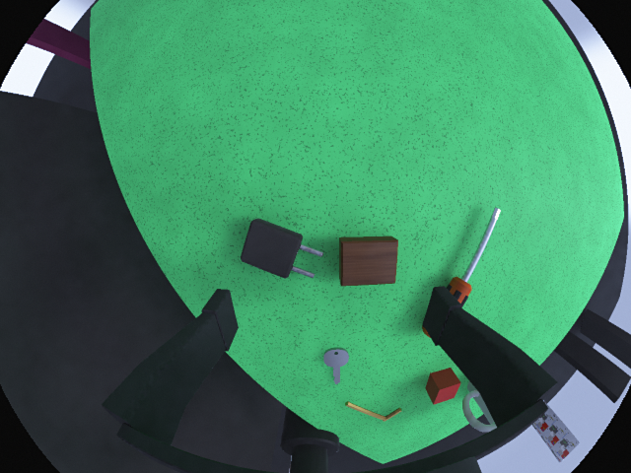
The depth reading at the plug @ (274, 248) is 15.9 cm.
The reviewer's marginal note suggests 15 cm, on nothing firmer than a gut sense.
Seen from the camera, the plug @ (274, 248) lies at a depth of 15.9 cm.
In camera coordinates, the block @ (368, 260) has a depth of 15.7 cm.
